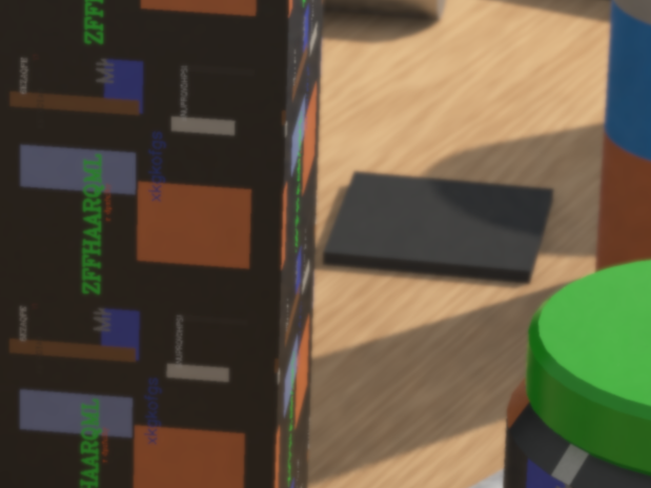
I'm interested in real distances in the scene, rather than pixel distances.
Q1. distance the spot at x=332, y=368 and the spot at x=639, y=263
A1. about 25.8 centimeters

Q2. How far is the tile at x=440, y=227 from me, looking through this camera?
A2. about 125.9 centimeters

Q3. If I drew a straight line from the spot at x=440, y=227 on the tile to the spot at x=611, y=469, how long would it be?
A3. about 37.8 centimeters

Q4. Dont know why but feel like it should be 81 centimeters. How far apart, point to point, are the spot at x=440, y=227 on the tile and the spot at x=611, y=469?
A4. about 37.8 centimeters

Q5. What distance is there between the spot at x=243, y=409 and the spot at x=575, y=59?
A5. about 39.8 centimeters

